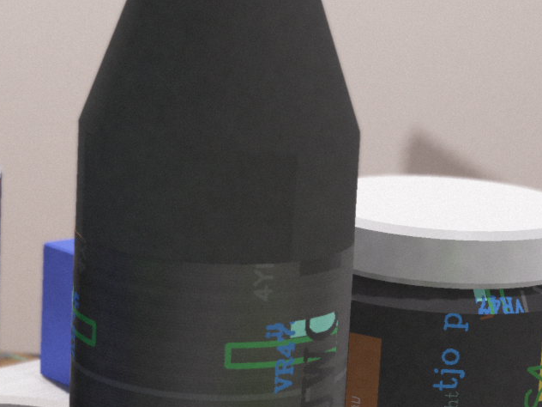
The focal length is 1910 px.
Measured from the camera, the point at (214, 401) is 38.7 cm away.
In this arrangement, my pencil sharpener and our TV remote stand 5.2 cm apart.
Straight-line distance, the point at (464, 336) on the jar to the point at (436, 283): 1.5 cm.
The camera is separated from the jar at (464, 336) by 47.5 cm.
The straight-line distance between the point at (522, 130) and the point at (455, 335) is 291.2 cm.
